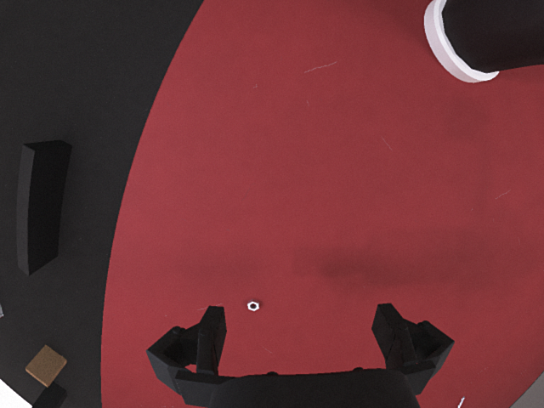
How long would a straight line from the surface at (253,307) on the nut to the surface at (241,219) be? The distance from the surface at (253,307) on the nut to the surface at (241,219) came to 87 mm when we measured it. 87 mm.
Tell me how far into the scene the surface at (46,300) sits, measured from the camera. Approximately 1297 mm.
